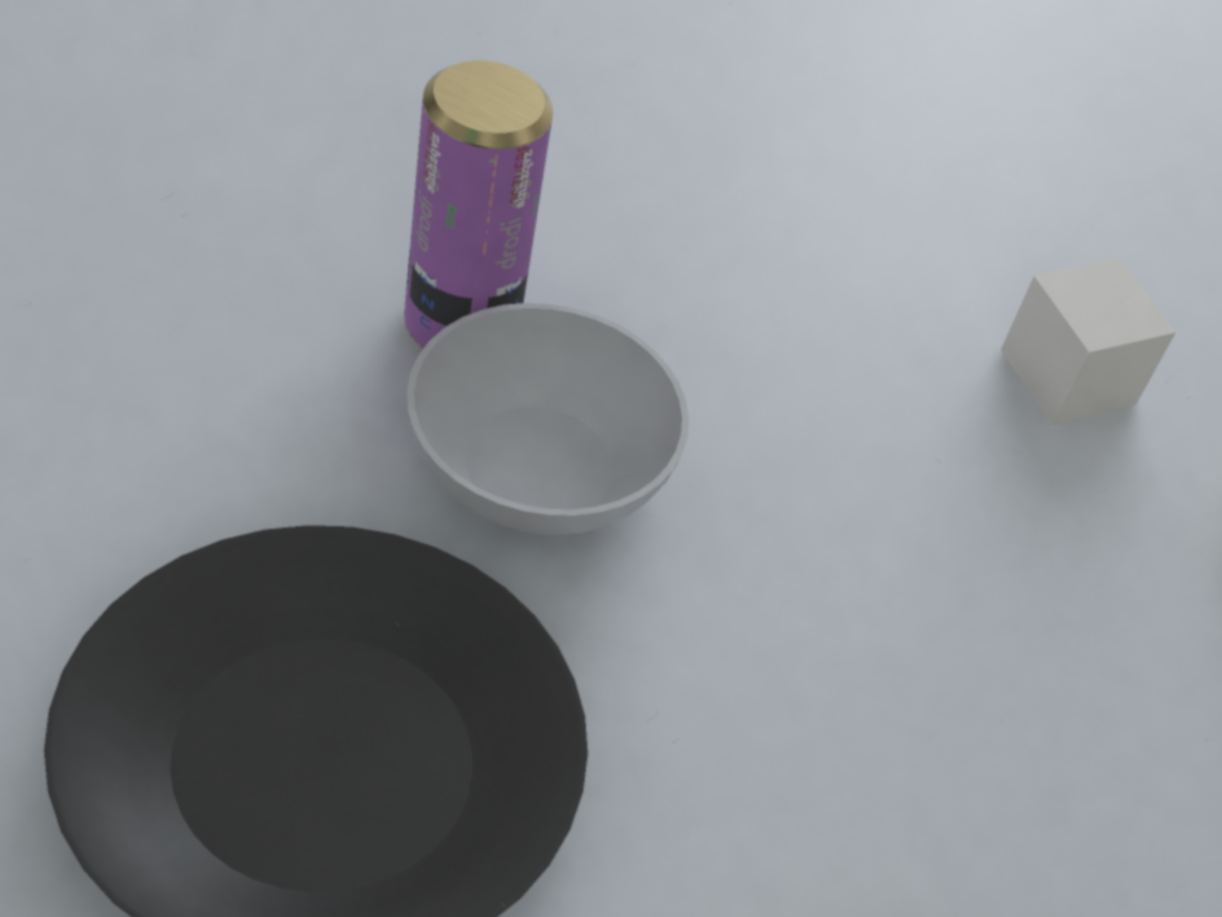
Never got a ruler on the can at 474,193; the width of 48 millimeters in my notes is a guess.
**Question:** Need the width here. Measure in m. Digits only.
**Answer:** 0.051

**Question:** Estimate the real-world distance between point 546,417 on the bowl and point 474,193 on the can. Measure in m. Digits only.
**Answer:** 0.113

